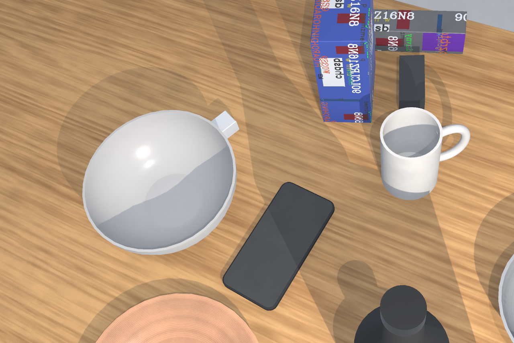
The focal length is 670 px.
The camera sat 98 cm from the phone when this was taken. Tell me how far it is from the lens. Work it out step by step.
Distance = 98.0 cm (your figure)
Answer: 98.0 cm
